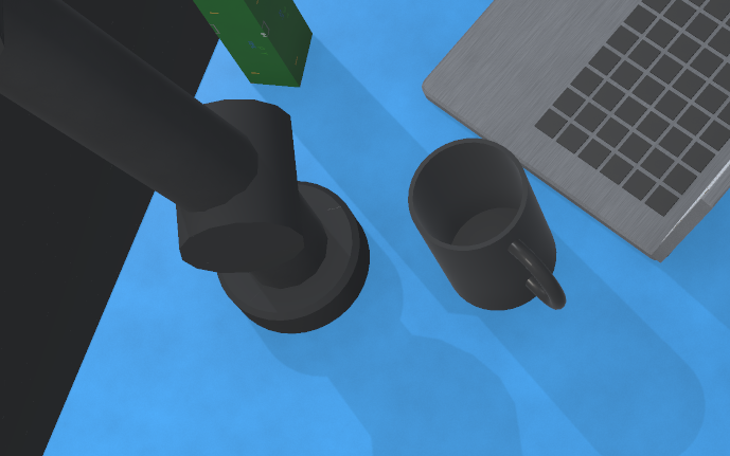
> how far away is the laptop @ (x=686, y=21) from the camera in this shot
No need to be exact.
about 127 cm
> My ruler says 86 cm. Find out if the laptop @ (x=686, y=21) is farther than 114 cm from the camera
no
